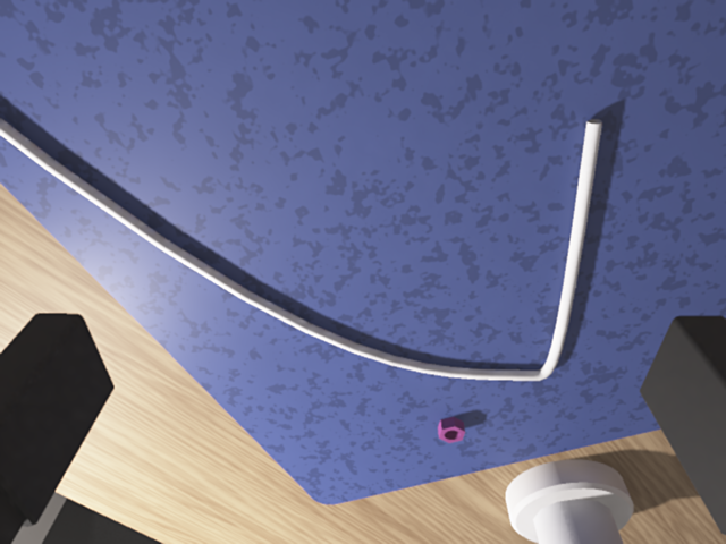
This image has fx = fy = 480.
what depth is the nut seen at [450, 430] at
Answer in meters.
0.326 m
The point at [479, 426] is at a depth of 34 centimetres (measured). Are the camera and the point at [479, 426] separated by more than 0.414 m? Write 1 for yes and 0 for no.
0
